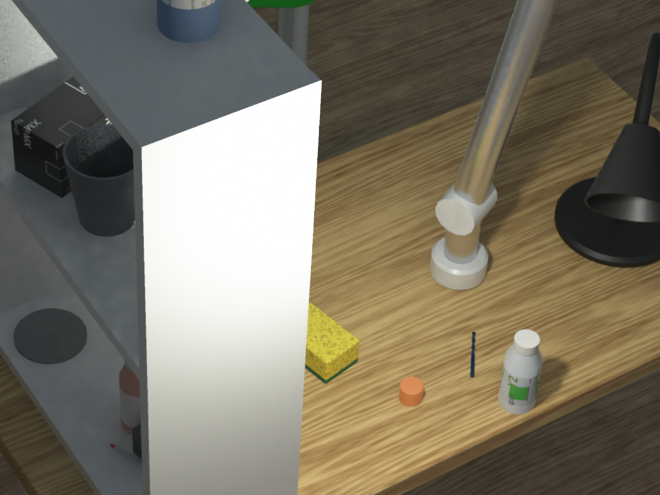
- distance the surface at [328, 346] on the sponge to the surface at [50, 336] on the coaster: 34 centimetres
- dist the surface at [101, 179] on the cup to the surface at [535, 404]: 66 centimetres
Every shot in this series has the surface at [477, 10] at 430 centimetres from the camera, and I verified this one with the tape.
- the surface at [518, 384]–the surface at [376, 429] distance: 17 centimetres
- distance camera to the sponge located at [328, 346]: 244 centimetres
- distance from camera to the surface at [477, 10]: 430 centimetres
